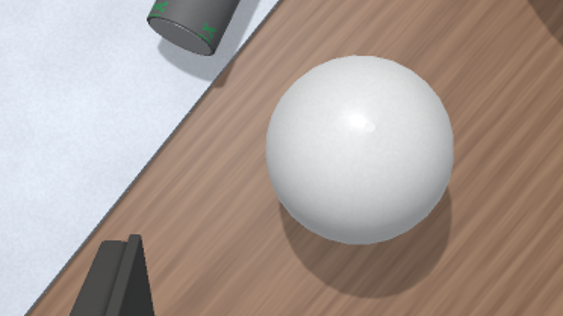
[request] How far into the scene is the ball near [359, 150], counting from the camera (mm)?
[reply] About 146 millimetres
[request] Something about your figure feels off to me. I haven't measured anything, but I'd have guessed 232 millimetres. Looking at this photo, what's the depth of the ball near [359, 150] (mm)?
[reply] About 146 millimetres
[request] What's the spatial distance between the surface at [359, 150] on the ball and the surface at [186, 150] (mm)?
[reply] About 59 millimetres
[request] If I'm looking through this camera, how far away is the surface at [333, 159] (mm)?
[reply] About 147 millimetres
